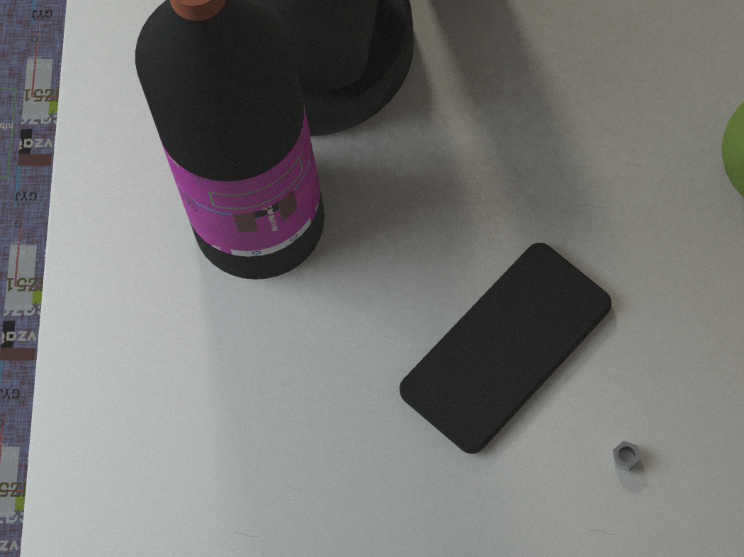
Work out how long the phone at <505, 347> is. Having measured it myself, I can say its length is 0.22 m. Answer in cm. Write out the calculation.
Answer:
True size = 22.0 cm (your figure)
There's nothing to calculate: the length is 22.0 cm.
